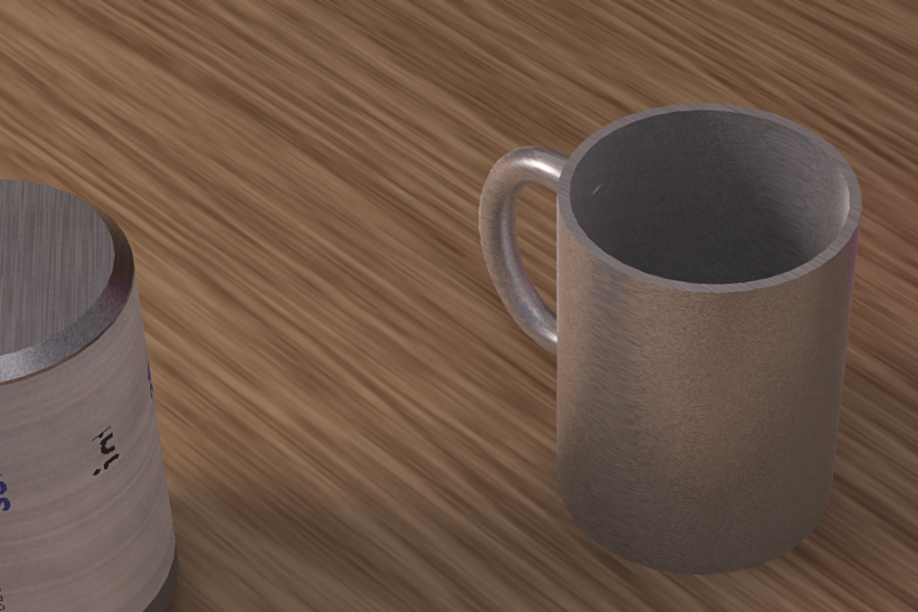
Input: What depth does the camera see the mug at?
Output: 23.5 inches
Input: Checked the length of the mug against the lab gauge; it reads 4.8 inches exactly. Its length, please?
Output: 4.8 inches
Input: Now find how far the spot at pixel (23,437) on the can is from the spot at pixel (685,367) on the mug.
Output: 6.2 inches
